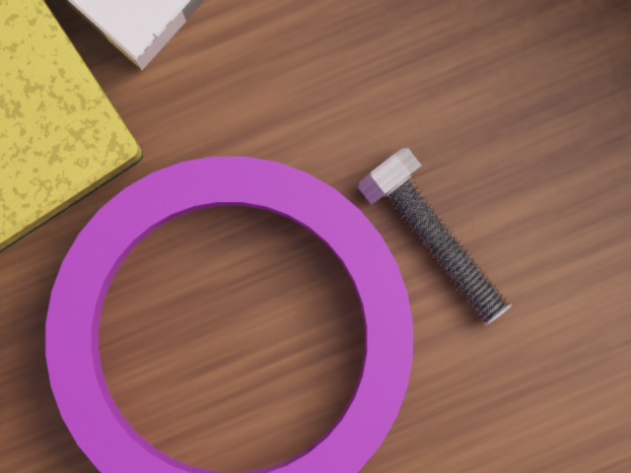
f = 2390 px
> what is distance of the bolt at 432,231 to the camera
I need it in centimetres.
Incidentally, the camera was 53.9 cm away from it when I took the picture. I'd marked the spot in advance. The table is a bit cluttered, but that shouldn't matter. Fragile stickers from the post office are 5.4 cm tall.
53.9
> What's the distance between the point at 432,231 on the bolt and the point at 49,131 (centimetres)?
8.9
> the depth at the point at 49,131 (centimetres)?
52.5
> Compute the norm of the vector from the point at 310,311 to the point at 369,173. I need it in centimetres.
3.5
